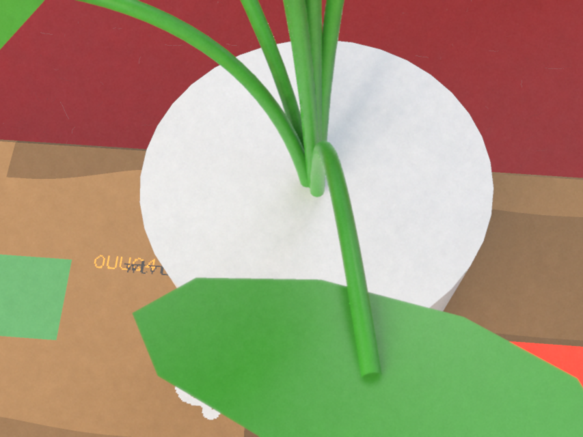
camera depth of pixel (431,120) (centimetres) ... 39
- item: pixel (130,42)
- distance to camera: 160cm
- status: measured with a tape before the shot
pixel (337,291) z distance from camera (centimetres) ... 28
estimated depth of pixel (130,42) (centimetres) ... 160
